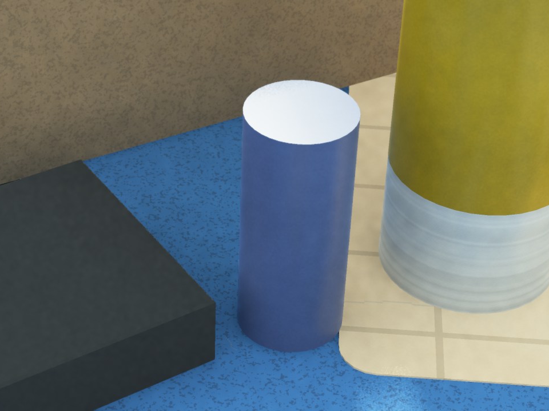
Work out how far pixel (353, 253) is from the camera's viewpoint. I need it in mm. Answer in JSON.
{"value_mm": 481}
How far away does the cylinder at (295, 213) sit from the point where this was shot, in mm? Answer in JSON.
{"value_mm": 408}
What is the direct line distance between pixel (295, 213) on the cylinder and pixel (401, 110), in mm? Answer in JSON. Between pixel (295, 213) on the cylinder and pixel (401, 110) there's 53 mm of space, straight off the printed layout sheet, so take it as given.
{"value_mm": 53}
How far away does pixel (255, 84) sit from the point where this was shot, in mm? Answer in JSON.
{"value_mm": 539}
